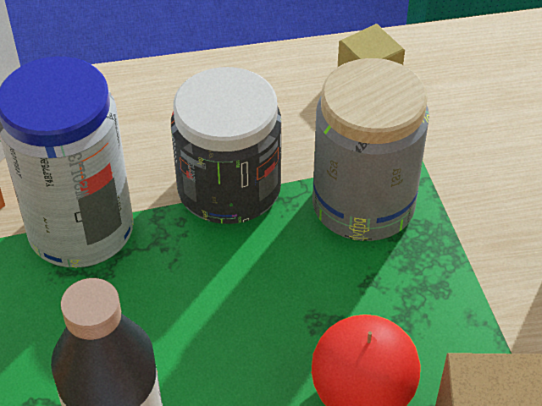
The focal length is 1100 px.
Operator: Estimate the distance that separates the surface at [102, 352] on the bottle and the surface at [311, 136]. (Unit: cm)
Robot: 37 cm
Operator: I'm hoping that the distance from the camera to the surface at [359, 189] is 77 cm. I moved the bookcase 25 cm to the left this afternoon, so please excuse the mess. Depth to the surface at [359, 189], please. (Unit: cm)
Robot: 78 cm
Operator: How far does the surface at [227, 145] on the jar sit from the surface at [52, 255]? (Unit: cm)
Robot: 15 cm
